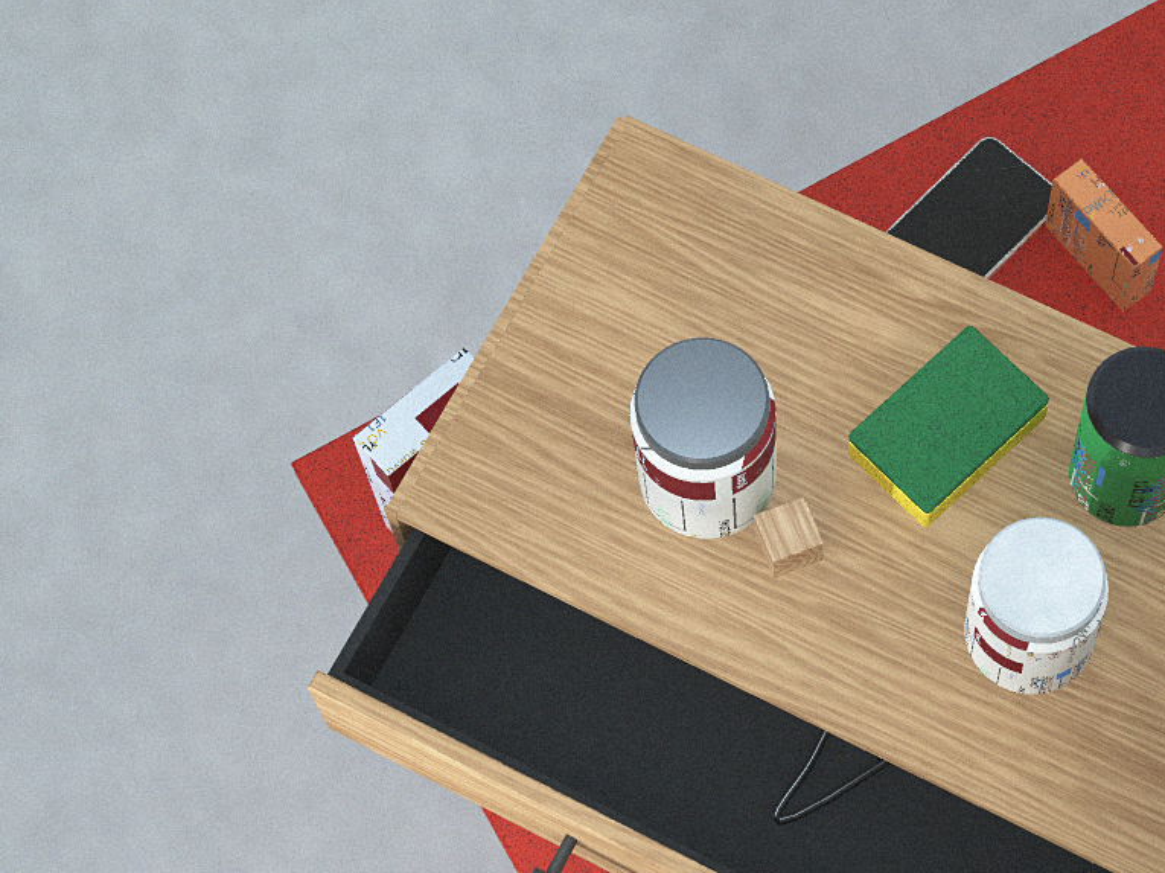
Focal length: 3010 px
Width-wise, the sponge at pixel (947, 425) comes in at 0.2 ft.
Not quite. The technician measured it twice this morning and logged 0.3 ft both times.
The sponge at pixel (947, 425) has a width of 0.3 ft.
